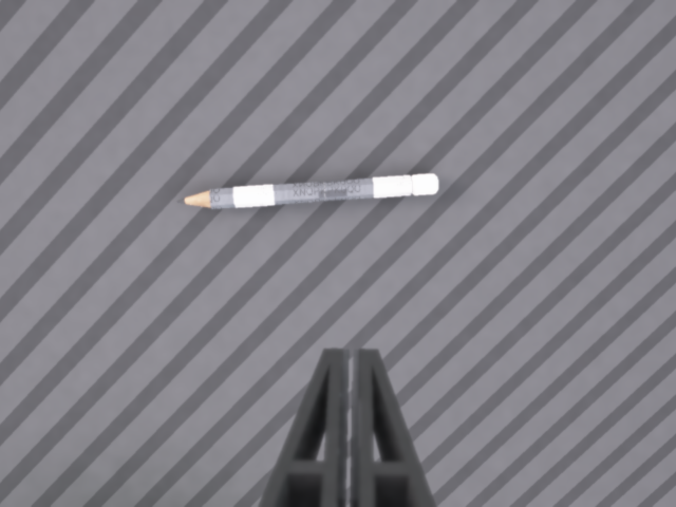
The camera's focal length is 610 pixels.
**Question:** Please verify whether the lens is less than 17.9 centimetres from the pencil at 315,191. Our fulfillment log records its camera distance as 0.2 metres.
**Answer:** No

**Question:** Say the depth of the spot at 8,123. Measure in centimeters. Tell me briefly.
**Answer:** Depth: 19.4 centimetres.

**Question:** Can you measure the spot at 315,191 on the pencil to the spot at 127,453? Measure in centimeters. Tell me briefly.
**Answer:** Straight line: 11.9 centimetres.

